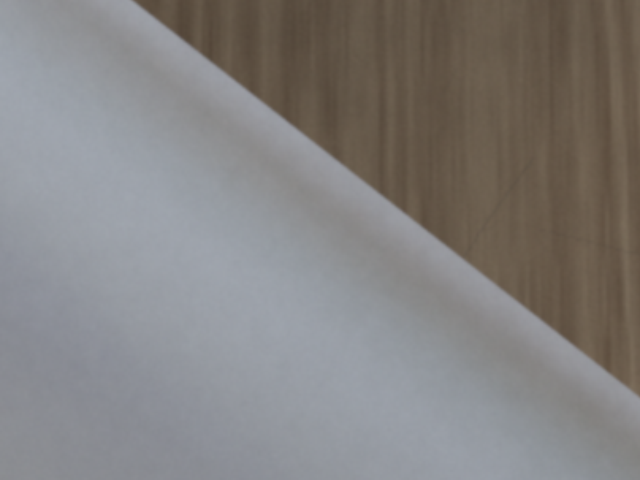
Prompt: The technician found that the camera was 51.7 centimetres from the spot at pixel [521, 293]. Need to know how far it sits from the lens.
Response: 51.7 centimetres

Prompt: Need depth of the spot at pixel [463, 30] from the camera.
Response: roughly 52.6 centimetres

